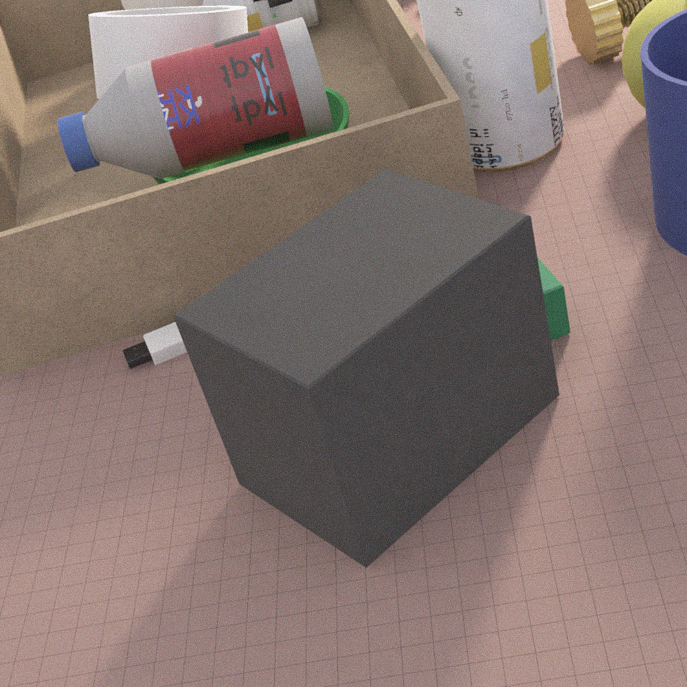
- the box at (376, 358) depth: 41.6 centimetres
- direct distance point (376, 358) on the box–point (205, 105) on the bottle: 25.6 centimetres
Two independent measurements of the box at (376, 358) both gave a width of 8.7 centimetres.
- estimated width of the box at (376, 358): 8.7 centimetres
